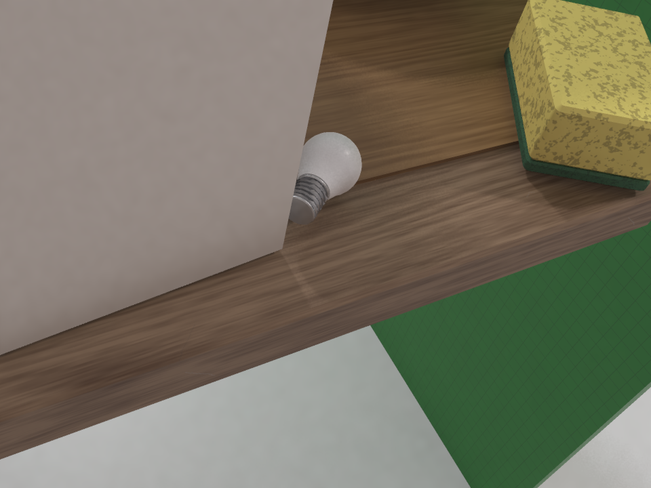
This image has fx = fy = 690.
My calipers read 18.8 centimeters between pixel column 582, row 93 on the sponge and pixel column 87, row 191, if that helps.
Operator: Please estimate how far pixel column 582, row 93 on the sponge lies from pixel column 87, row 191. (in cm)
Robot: 18.8 centimeters
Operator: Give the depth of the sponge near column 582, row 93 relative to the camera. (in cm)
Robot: The camera is 26.2 centimeters from the sponge near column 582, row 93.
